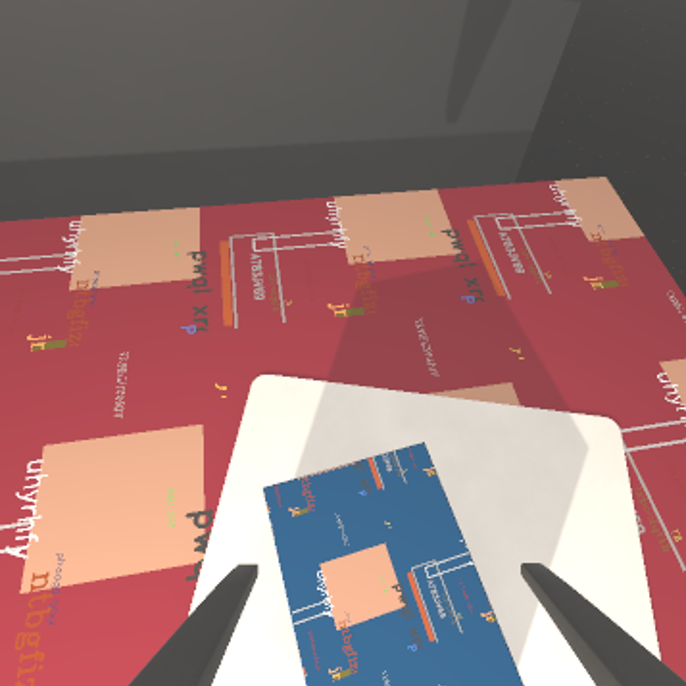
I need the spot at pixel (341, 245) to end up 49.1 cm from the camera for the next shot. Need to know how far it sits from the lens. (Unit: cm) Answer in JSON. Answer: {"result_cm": 41.4}
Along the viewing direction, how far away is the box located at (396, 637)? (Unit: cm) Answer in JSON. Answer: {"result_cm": 18.6}
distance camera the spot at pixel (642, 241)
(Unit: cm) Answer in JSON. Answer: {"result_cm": 42.6}
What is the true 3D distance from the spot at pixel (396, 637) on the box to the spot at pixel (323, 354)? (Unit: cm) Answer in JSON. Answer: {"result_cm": 20}
